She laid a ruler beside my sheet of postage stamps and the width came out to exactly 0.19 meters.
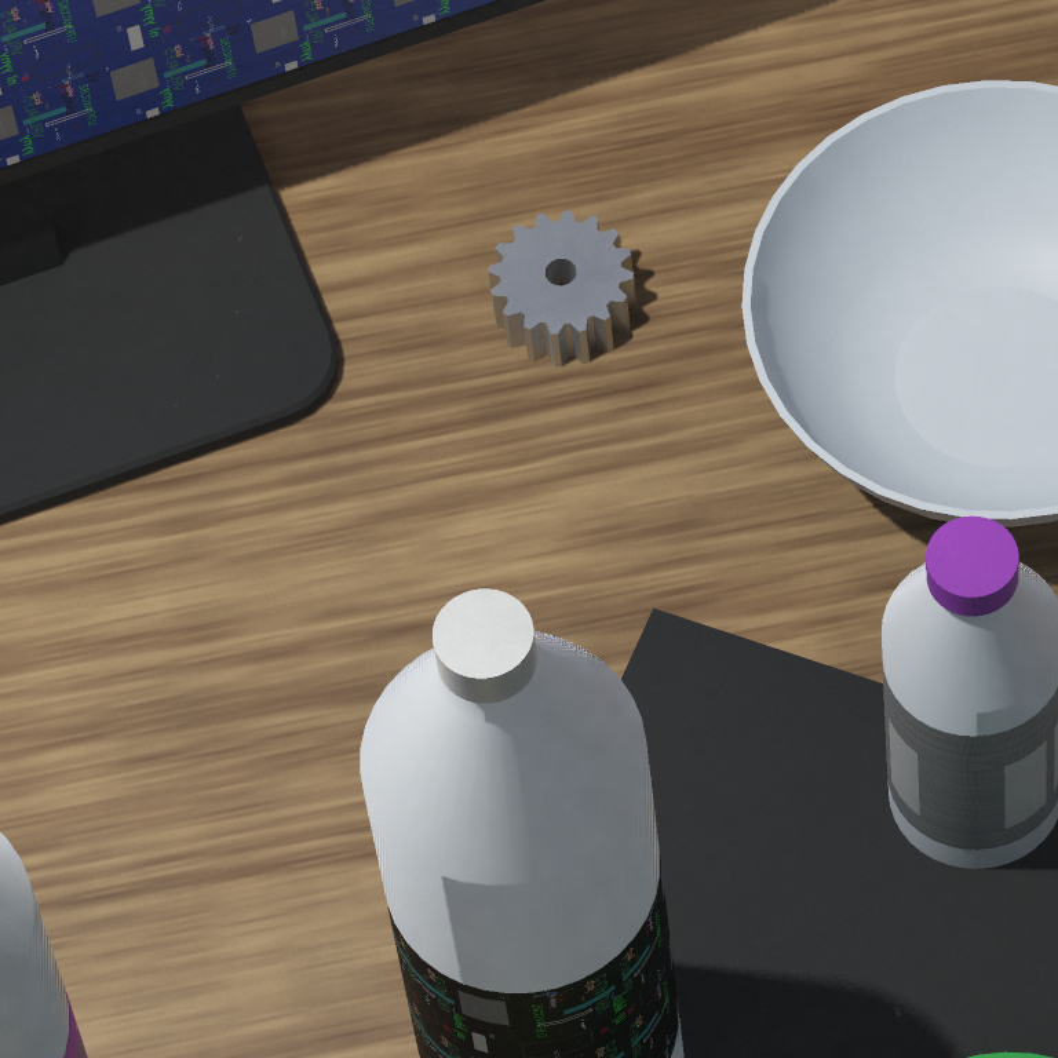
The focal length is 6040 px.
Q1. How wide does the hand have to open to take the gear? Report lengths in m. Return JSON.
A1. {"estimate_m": 0.05}

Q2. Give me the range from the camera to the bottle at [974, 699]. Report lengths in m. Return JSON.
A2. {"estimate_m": 1.98}

